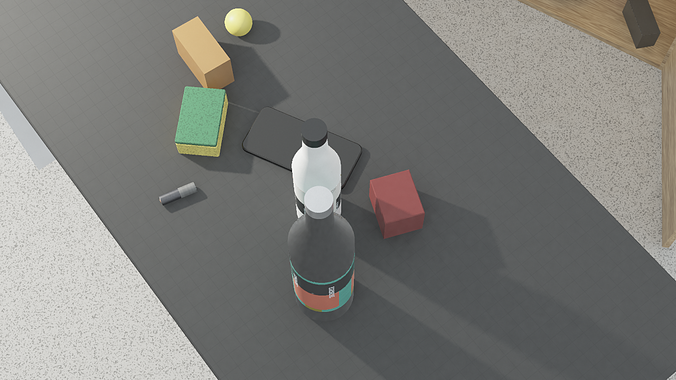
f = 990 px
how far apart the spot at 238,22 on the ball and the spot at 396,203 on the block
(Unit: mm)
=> 366
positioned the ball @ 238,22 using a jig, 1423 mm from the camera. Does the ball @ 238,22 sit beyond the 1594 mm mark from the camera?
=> no
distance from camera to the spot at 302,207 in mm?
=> 1275
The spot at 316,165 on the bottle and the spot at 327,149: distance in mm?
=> 26
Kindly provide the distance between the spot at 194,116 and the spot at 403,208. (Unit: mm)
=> 317
